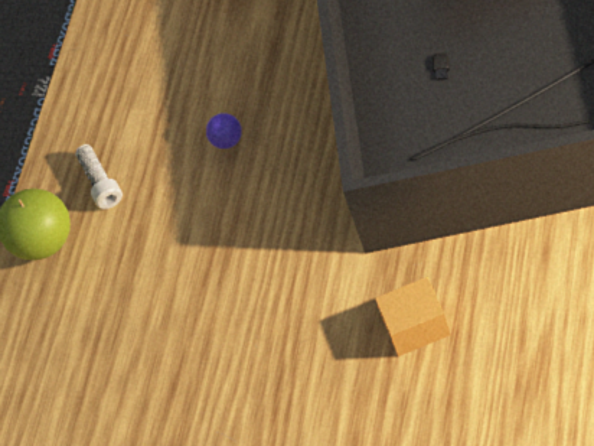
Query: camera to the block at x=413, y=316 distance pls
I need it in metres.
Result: Approximately 2.09 meters.
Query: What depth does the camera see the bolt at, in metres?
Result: Approximately 2.28 meters.
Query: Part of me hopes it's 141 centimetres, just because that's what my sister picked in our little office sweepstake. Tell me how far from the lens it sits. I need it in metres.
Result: Approximately 2.28 meters.
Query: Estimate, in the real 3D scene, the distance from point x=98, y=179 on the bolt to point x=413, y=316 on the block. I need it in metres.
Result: Approximately 0.42 meters.
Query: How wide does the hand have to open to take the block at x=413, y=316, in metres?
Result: Approximately 0.06 meters.
